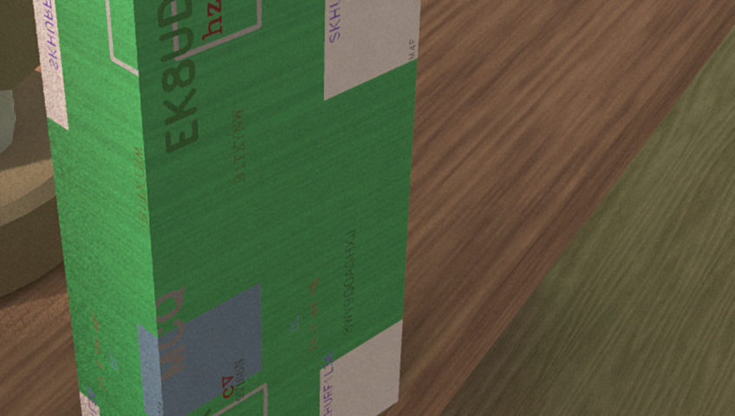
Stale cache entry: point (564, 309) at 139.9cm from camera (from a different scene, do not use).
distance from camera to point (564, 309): 193.8cm
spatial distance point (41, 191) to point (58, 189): 12.2cm
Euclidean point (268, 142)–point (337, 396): 10cm
